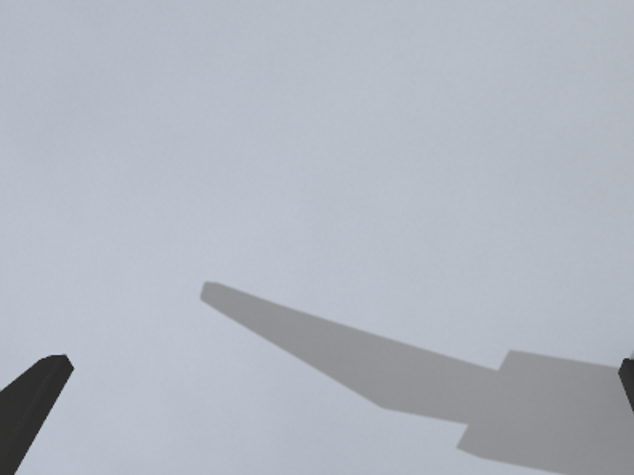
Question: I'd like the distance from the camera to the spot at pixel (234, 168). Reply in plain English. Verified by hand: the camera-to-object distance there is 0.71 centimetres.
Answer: 0.71 centimetres can't be right. It looks like about 11.9 centimetres.

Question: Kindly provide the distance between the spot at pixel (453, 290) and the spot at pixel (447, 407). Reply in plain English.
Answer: About 2.6 centimetres, straight-line.

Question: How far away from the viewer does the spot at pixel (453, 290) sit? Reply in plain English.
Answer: About 10.7 centimetres.

